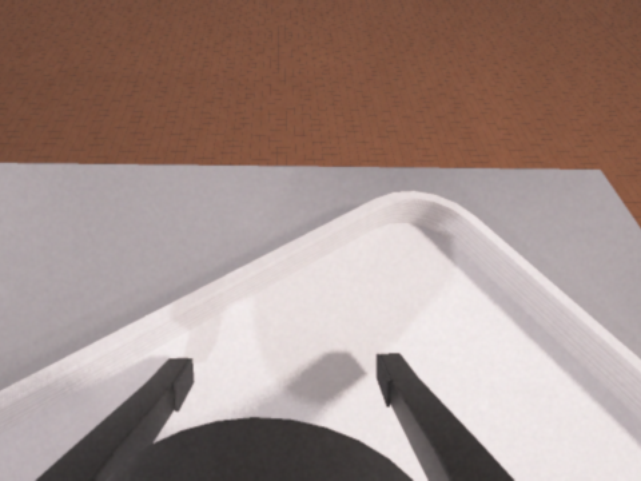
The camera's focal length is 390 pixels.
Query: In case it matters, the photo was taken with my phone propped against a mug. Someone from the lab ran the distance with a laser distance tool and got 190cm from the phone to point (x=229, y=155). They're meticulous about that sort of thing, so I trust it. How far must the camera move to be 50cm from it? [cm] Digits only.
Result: 140
